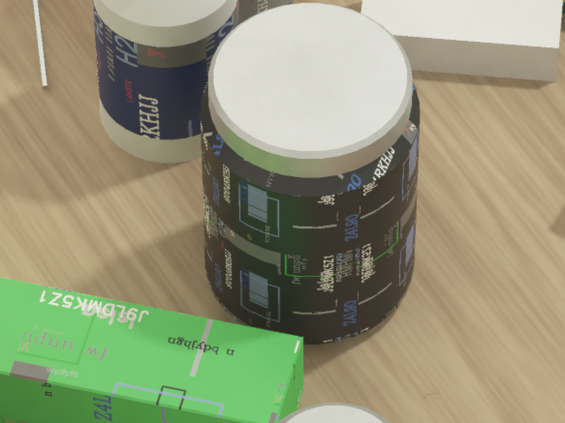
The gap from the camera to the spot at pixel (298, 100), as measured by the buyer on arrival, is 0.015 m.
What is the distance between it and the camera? Roughly 1.43 m. The 0.015 m figure must have the wrong number or unit.
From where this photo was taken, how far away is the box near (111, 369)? 1.46 m.
